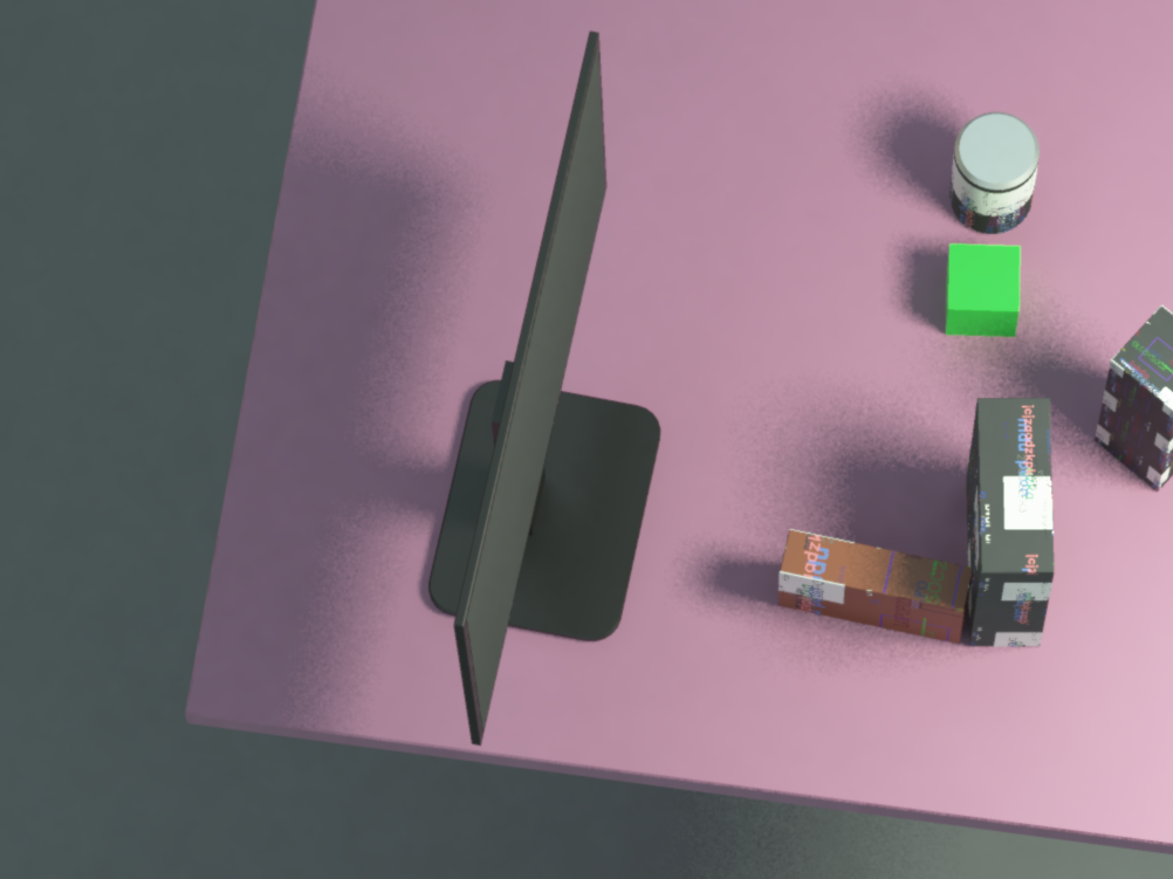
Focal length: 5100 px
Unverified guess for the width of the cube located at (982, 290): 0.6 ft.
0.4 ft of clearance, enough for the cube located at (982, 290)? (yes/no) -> yes
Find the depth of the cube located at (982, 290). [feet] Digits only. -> 14.6
